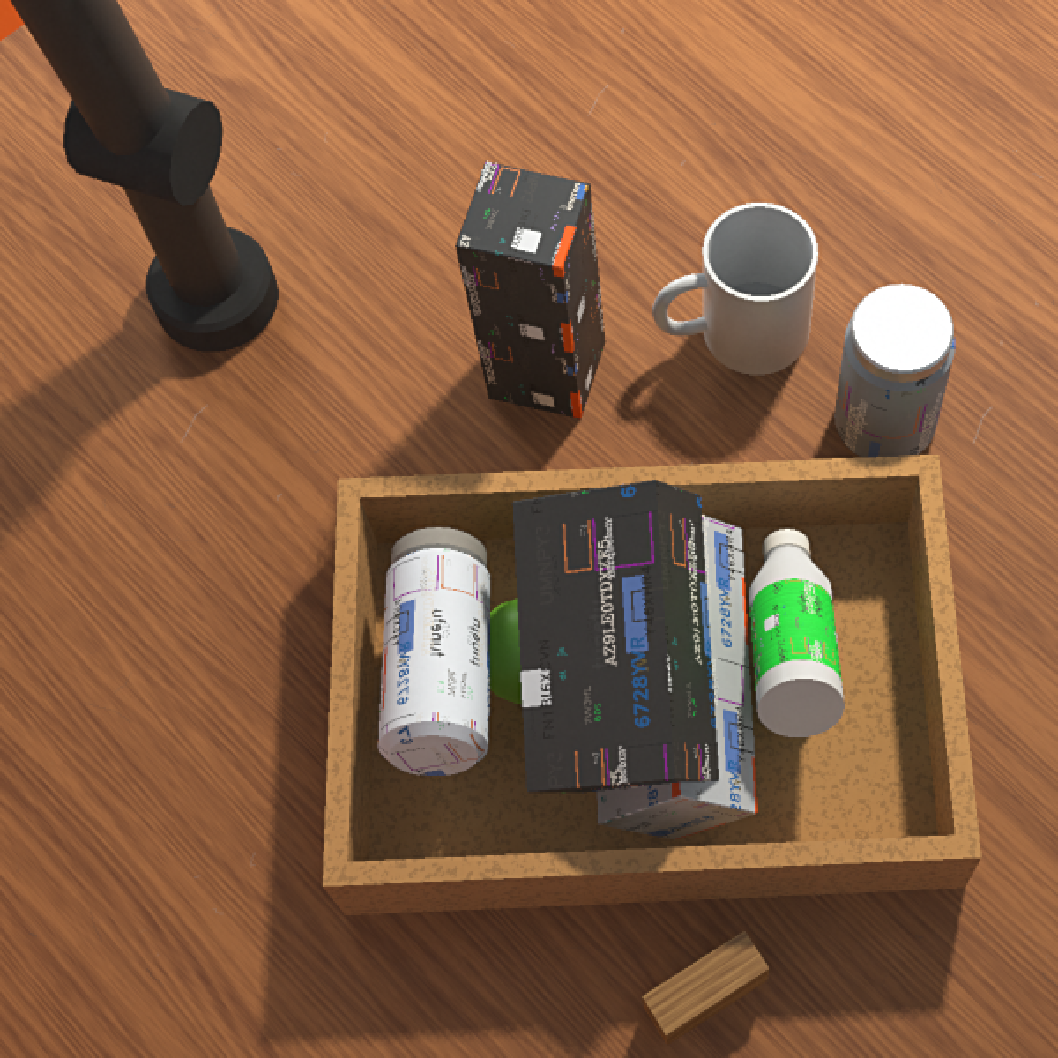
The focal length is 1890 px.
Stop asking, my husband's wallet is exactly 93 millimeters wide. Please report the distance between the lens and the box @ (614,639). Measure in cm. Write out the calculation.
Physical span: about 11.1 cm
Endpoints: (520, 642), (709, 630)
Apparent span = sqrt((709 - 520)^2 + (642 - 630)^2) = 189 px
Distance = focal length * physical span / apparent span = 1890 * 11.1 / 189 = 111.0 cm
